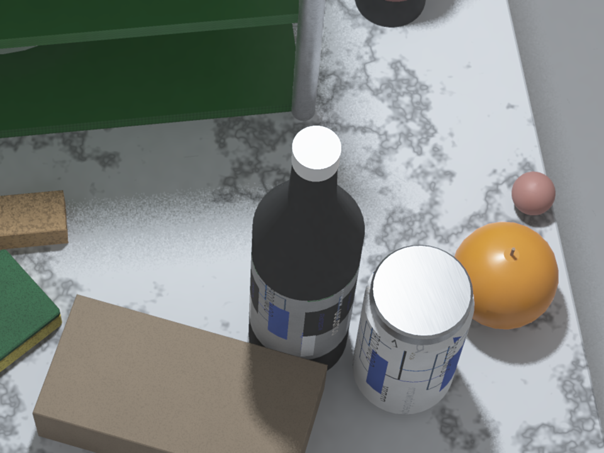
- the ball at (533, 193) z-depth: 1.42 m.
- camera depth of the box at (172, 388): 1.32 m.
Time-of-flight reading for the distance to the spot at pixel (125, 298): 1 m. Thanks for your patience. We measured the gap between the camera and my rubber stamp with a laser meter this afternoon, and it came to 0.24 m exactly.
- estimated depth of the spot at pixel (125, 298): 1 m.
